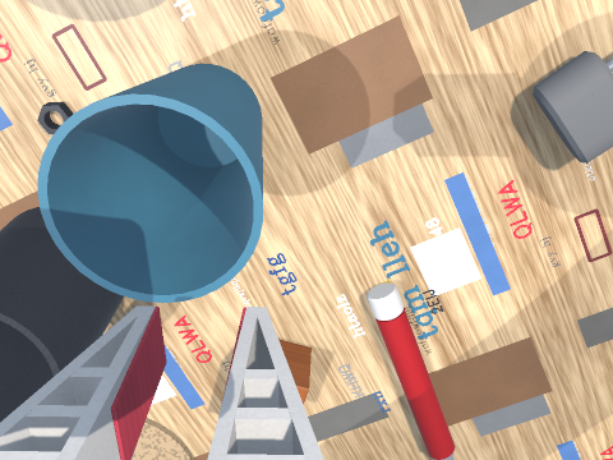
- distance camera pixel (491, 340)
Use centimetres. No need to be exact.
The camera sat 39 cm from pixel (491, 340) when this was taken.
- That's 39 cm.
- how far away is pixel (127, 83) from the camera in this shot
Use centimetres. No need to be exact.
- 33 cm.
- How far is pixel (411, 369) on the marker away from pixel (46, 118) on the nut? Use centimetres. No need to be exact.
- It comes to 24 cm.
